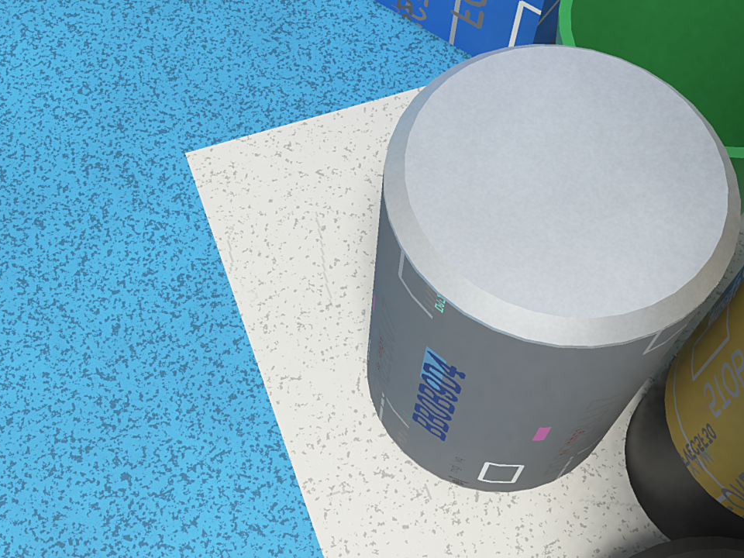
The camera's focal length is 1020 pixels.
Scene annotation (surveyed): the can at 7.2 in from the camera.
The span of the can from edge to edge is 2.6 in.
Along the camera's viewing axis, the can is 7.2 in out.
